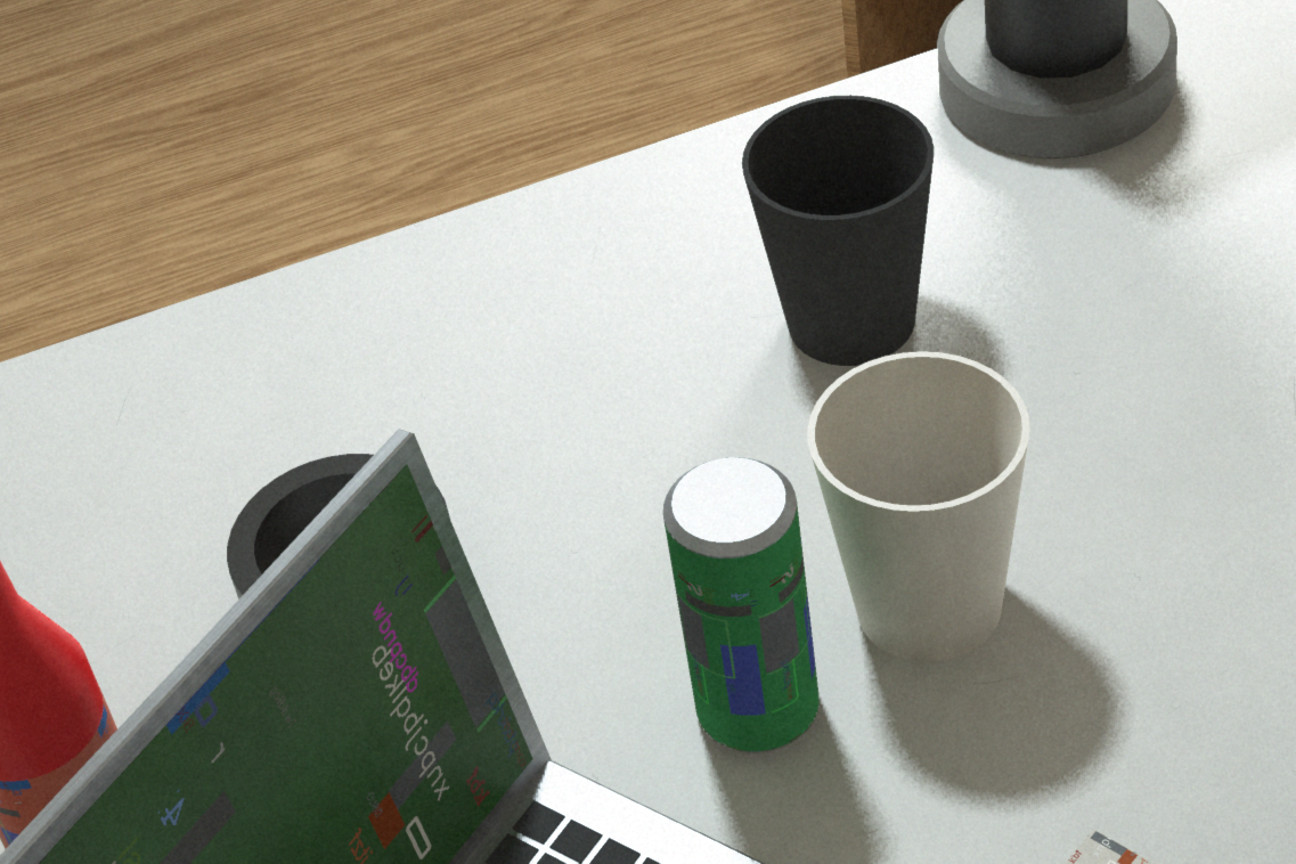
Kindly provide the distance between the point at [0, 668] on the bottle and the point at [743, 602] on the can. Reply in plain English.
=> ~28.8 centimetres
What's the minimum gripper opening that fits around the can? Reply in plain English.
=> Maybe 5.2 centimetres.
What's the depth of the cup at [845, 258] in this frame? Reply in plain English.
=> 119.4 centimetres or so.
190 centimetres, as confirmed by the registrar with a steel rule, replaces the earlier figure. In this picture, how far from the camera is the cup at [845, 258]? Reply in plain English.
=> It's 190 centimetres away.
